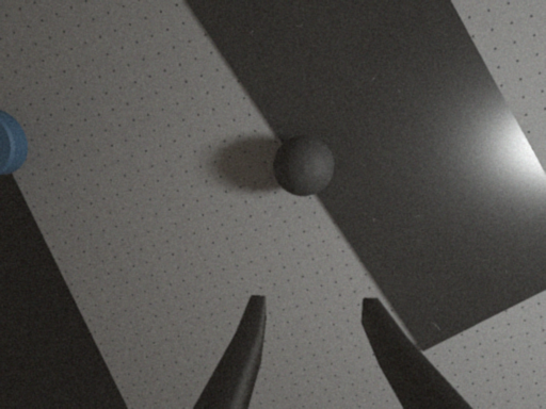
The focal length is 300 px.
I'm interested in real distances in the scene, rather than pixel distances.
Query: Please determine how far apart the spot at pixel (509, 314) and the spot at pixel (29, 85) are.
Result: Straight line: 0.721 meters.
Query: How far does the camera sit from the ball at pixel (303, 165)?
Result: About 0.319 meters.
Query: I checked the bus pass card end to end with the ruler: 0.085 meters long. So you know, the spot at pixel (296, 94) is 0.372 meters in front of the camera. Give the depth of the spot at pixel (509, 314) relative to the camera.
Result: 0.417 meters.
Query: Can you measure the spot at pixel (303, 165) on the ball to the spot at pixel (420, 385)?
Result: It comes to 0.265 meters.
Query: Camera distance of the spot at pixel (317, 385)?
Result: The depth is 0.463 meters.
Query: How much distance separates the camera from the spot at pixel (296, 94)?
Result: 0.372 meters, going by the figure you gave.
